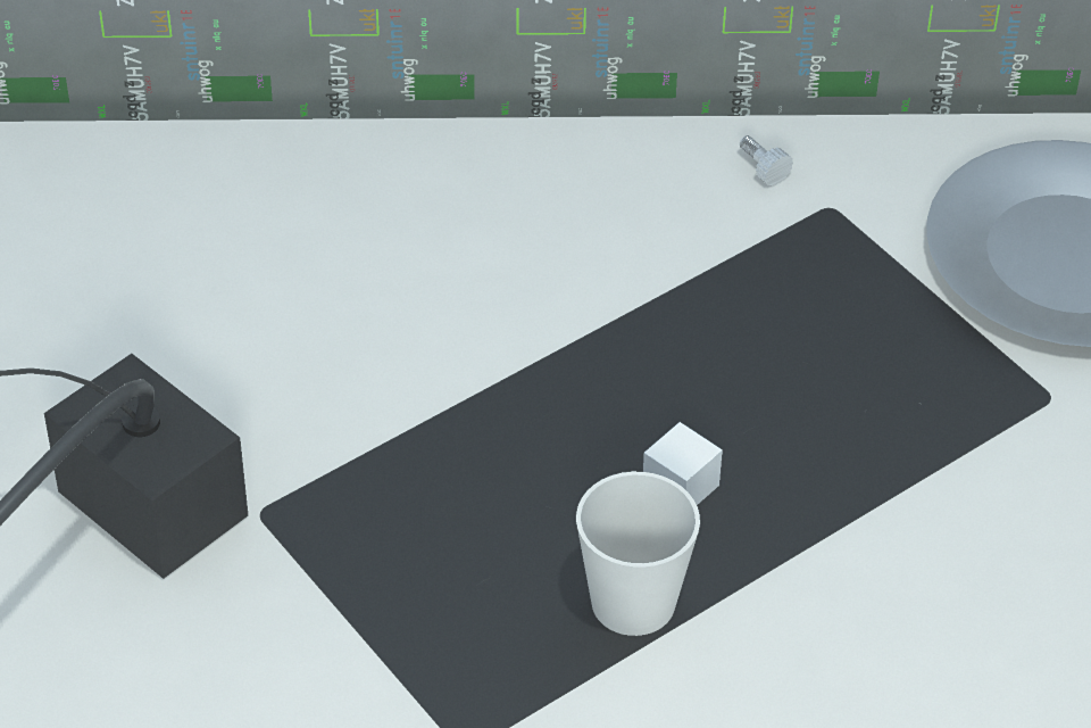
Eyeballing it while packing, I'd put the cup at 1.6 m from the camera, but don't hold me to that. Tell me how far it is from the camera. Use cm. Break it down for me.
True size ≈ 7.4 cm
Endpoints: (585, 562), (694, 542)
Apparent size = sqrt((694 - 585)^2 + (562 - 542)^2) = 111 px
Focal length ≈ 2750 px
Depth = focal length * true size / apparent size = 2750 * 7.4 / 111 = 183.3 cm
